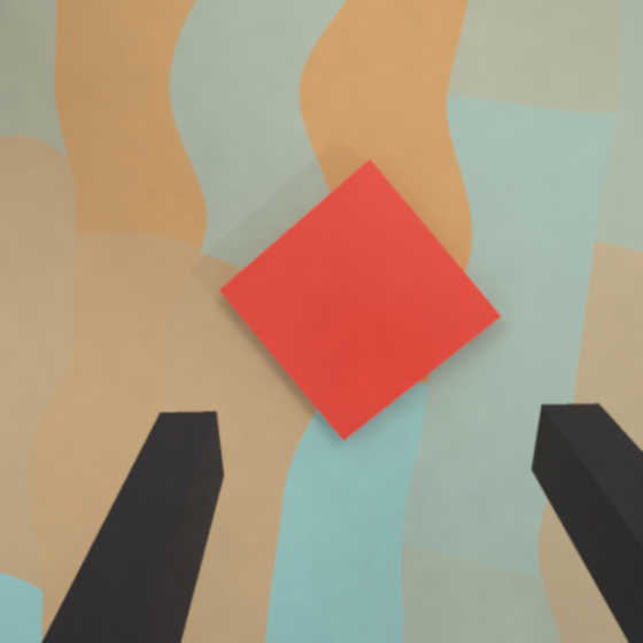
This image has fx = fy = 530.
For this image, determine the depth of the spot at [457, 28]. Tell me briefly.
19.1 cm from the camera.
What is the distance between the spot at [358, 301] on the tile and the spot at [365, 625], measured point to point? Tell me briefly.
Straight line: 12.8 cm.
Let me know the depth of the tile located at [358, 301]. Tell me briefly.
Depth: 19.5 cm.
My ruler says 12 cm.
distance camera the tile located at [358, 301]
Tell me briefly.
Depth: 12 cm.
